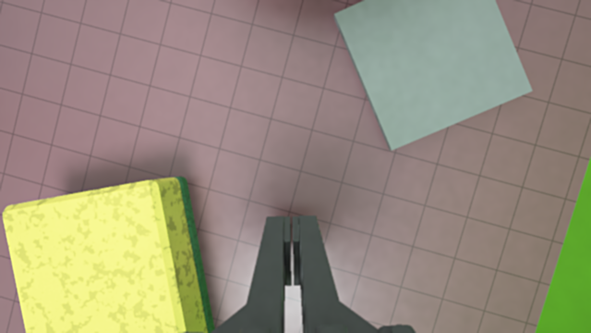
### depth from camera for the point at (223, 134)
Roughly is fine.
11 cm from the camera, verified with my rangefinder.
11 cm

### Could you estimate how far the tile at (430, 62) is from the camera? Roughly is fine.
10 cm

